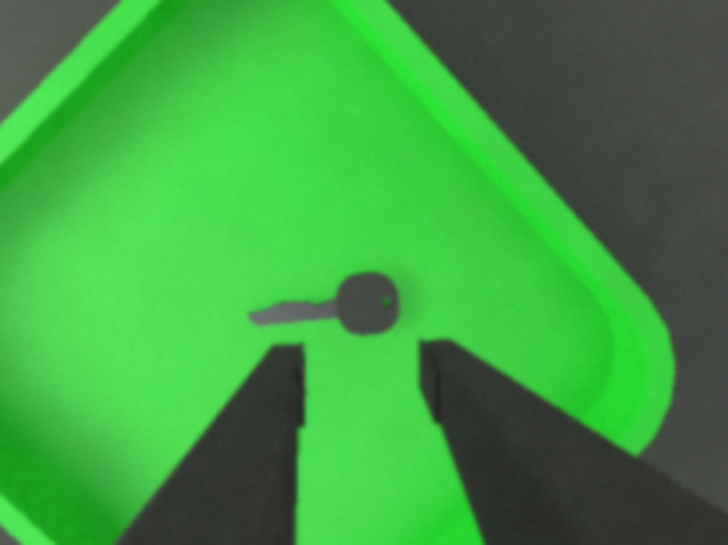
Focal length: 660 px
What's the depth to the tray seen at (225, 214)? Approx. 0.221 m
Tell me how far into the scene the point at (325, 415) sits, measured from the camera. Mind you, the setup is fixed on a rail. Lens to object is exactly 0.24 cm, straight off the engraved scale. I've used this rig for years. It looks closer to 0.239 m, so I'd double-check that 0.24 cm.
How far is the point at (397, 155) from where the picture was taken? Approx. 0.223 m
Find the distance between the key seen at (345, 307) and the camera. Approx. 0.228 m
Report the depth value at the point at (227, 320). Approx. 0.229 m
